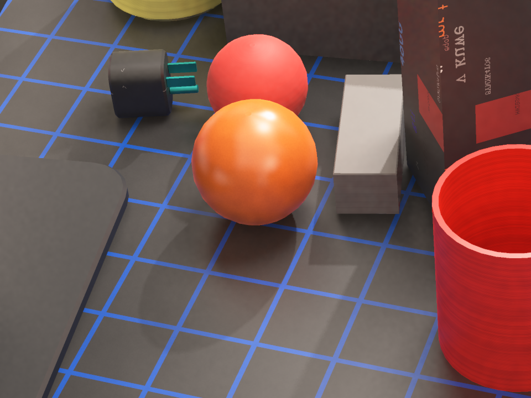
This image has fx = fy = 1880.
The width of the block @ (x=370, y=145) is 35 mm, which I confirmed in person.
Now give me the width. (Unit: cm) 3.5
